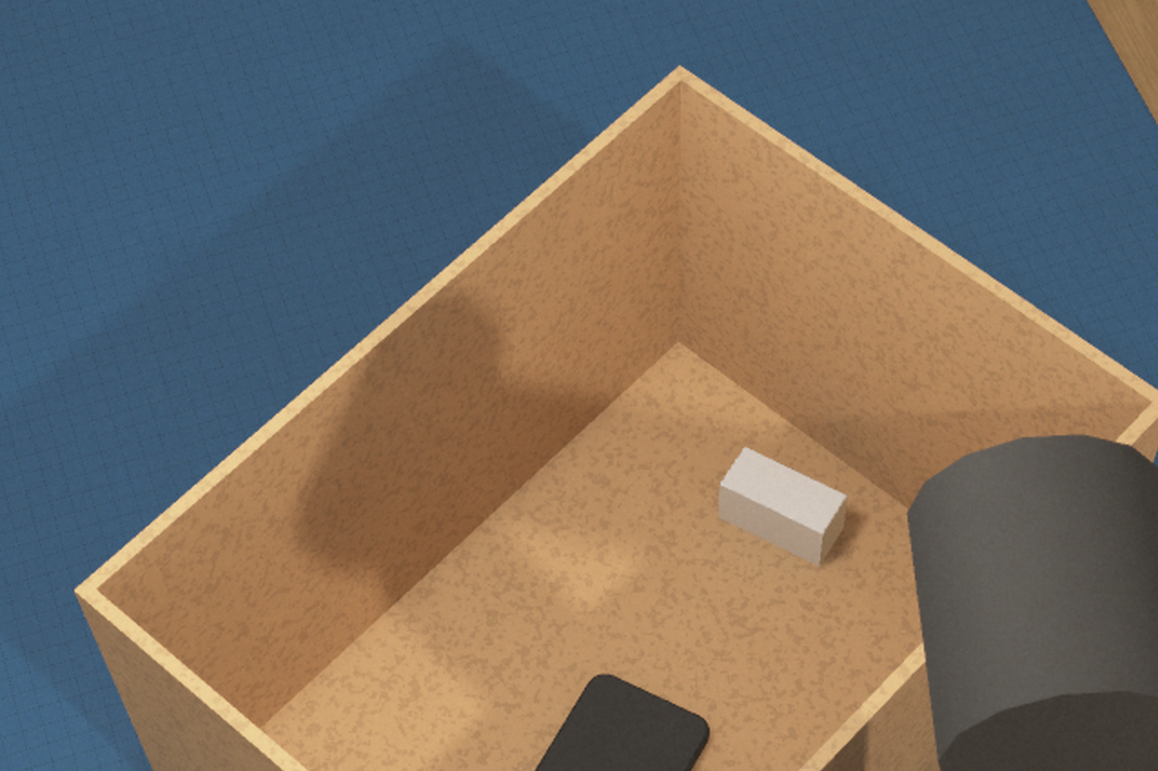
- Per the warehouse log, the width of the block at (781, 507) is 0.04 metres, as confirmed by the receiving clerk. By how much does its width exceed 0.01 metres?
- 0.03 metres
